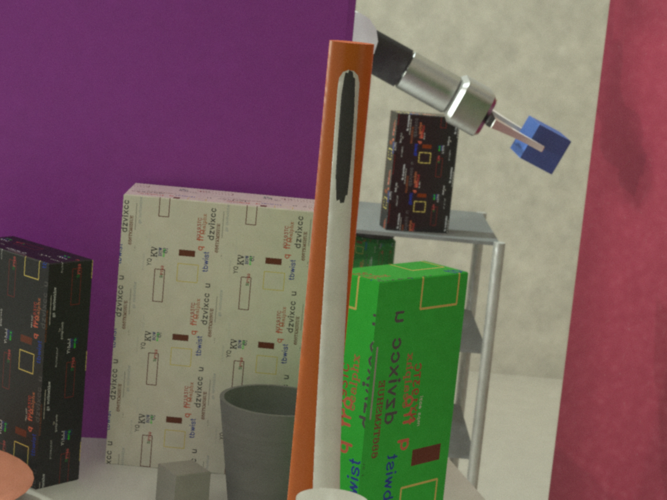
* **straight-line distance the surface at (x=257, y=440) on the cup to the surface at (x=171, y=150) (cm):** 24.7
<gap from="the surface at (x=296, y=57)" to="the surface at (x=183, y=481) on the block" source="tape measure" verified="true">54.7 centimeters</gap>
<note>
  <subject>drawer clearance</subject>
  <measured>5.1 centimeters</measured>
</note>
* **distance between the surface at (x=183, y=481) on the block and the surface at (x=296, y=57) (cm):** 54.7
